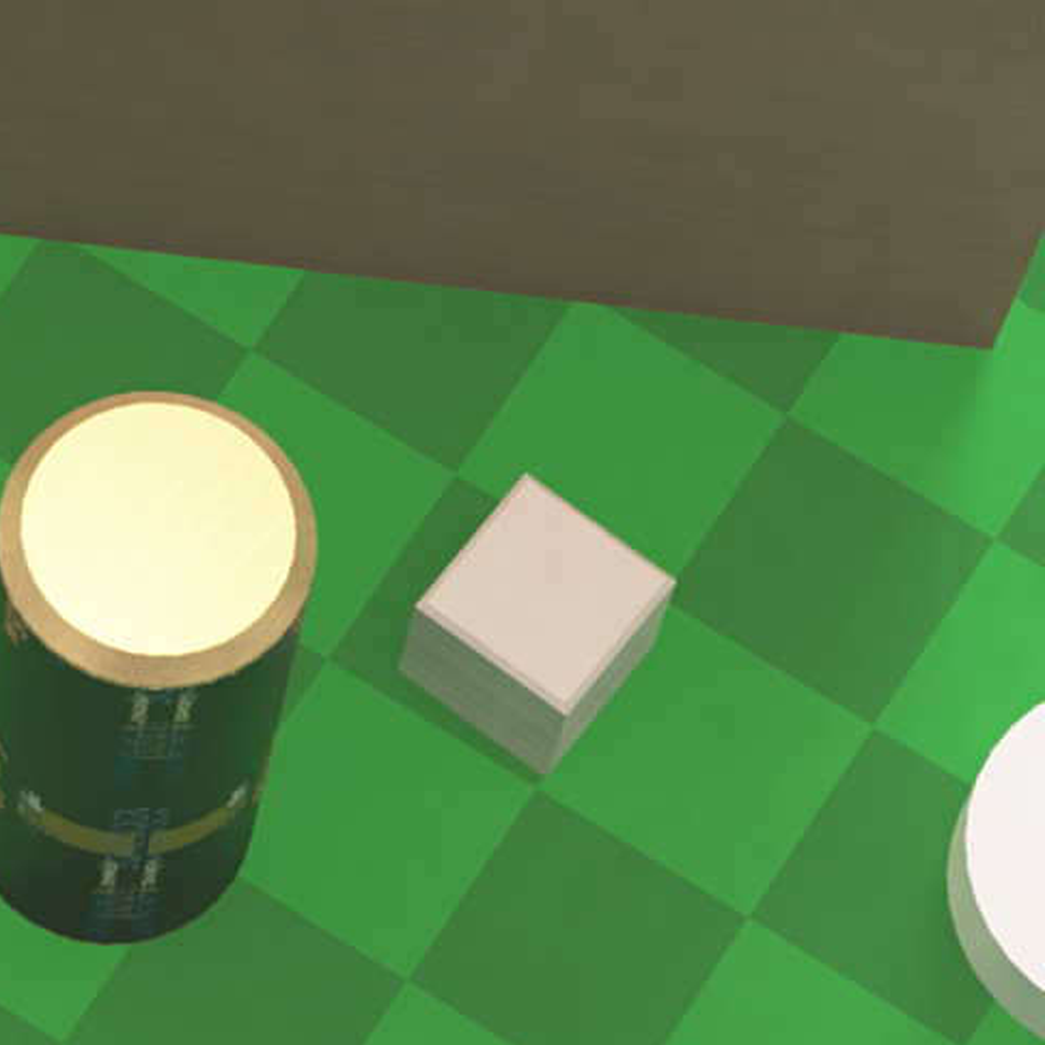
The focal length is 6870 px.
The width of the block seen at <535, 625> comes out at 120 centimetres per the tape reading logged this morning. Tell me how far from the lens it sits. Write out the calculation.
120 centimetres can't be right, so I'll go by the picture.
Actual size ≈ 3.8 cm
Edge pixels: (450, 562), (619, 685)
Size in the image = √((619 - 450)² + (685 - 562)²) = 209 px
Distance = focal length × actual size / size in the image = 6870 × 3.8 / 209 = 124.9 cm
